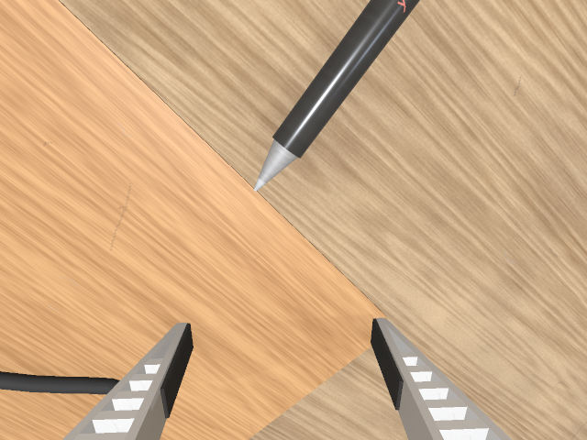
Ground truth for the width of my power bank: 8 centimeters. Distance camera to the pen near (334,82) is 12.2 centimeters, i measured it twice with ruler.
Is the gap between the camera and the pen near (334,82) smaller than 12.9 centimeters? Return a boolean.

true

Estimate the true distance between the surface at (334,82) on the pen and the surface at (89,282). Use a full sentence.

The Euclidean distance from the surface at (334,82) on the pen to the surface at (89,282) measures 14.5 centimeters.

